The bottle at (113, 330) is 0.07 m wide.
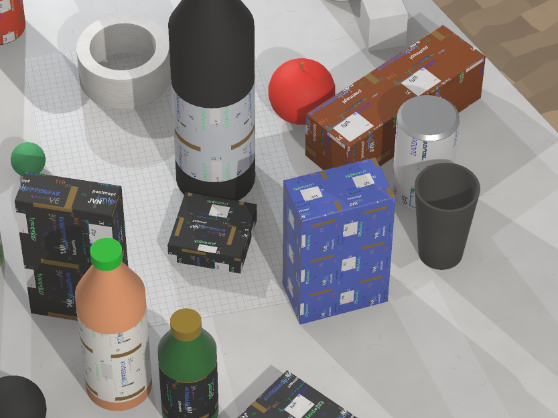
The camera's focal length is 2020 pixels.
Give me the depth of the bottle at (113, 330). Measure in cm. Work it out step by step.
True size = 7.0 cm (from the question)
Edges: (78, 327), (147, 321)
Apparent size = √((147 − 78)² + (327 − 321)²) = 69 px
Distance = focal length × true size ÷ apparent size = 2020 × 7.0 ÷ 69 = 204.9 cm
